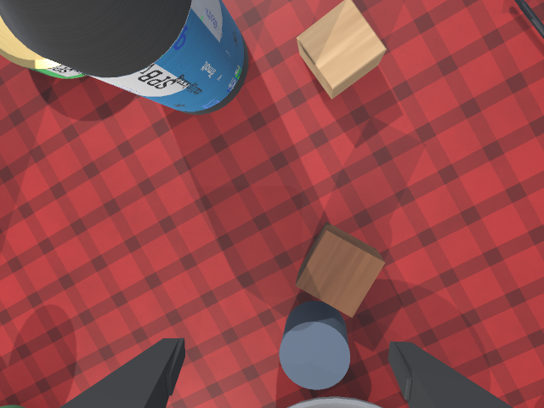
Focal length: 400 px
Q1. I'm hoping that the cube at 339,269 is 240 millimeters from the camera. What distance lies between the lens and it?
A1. 222 millimeters

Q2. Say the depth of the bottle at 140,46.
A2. 135 millimeters

